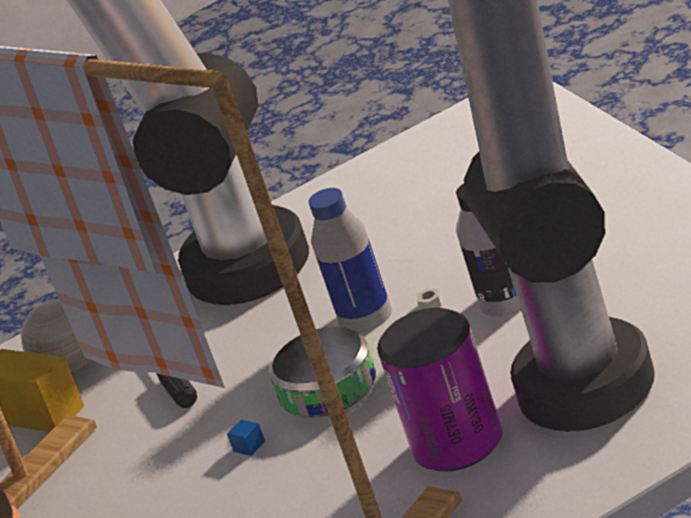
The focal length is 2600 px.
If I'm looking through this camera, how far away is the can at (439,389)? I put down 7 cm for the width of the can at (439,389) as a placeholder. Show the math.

Physical size: about 7.2 cm
Opposite edges: (395, 404), (484, 374)
Size in pixels = sqrt((484 - 395)^2 + (404 - 374)^2) = 94 px
Depth = focal length * physical size / size in pixels = 2600 * 7.2 / 94 = 199.1 cm
